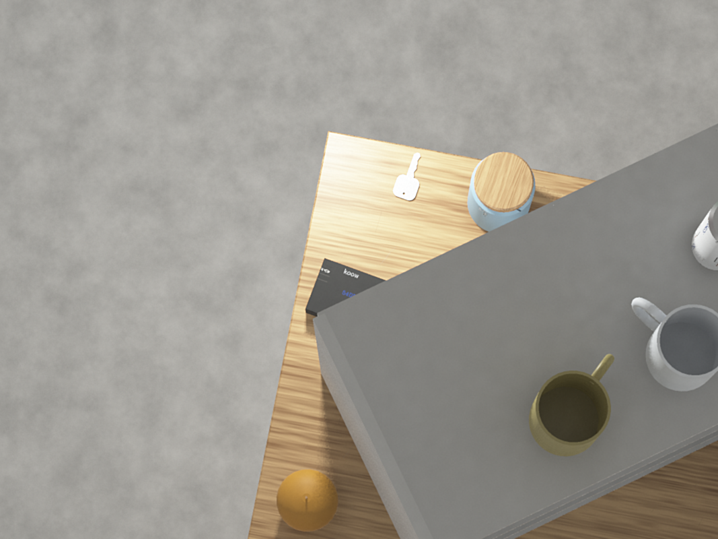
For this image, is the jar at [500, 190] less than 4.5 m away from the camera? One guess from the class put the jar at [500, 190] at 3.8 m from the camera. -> yes
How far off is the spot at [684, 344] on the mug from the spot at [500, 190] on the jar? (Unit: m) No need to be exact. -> approx. 0.4 m
